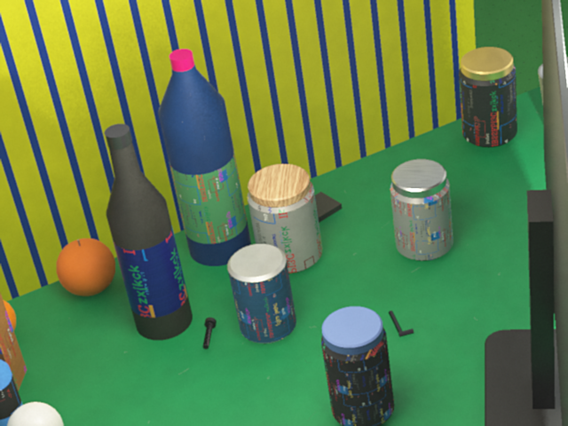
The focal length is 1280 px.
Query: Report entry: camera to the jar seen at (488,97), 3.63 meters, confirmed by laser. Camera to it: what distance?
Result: 3.63 meters
